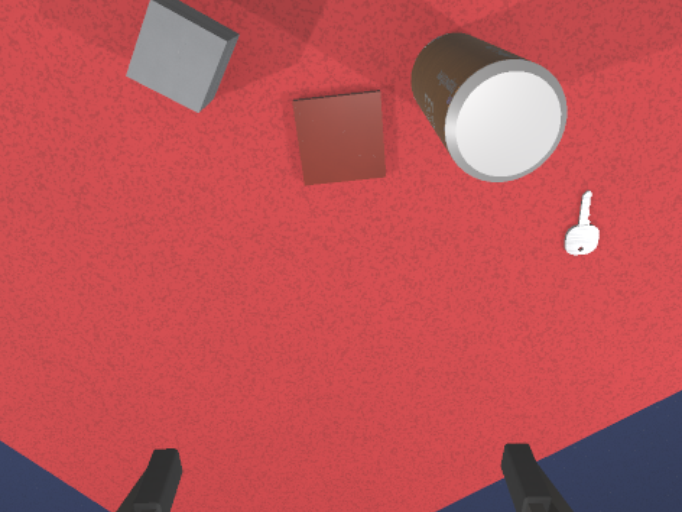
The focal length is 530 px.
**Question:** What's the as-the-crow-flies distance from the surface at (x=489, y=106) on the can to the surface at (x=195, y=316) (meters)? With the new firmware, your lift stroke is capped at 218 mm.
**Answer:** 0.298 m

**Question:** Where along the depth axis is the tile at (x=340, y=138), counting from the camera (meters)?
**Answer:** 0.362 m

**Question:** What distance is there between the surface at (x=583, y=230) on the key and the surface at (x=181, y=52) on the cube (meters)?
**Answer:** 0.302 m

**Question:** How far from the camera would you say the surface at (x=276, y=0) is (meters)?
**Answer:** 0.331 m

